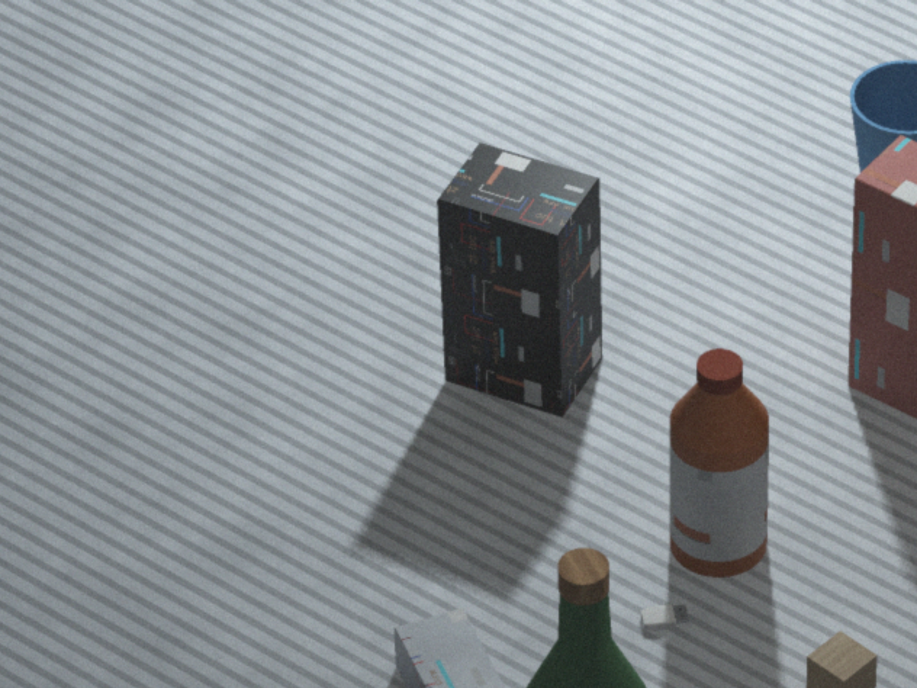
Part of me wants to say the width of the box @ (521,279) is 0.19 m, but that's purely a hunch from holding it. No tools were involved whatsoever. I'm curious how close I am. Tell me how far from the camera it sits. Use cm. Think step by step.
Actual span ≈ 10.7 cm
Opposite edges: (441, 281), (599, 278)
Span in pixels = √((599 - 441)² + (281 - 278)²) = 158 px
Focal length ≈ 5010 px
Depth = focal length · actual span / span in pixels = 5010 · 10.7 / 158 = 339.3 cm
